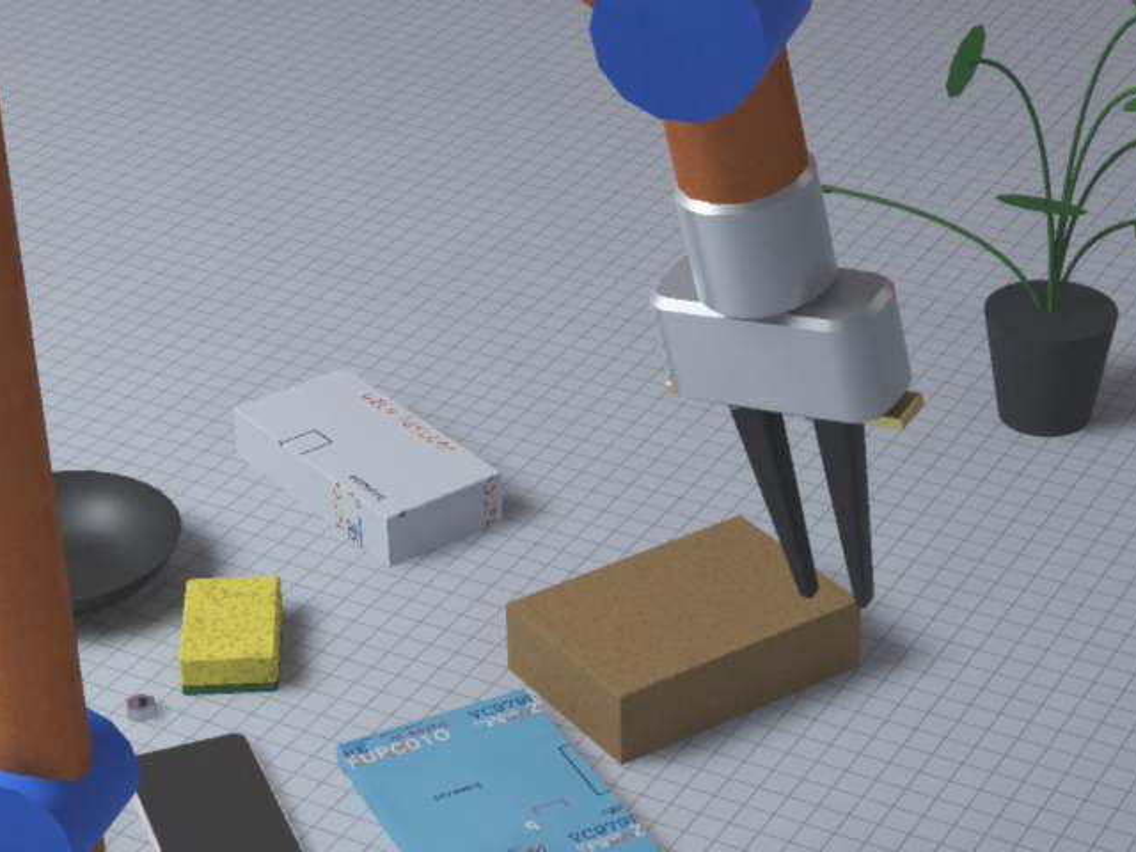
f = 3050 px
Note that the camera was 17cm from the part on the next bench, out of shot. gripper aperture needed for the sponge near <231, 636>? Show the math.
Distance ≈ 180.8 cm
Opposite edges: (181, 635), (281, 635)
Size in the image = 281 − 181 = 100 px
Real size = distance × size in the image ÷ focal length = 180.8 × 100 ÷ 3050 = 5.9 cm
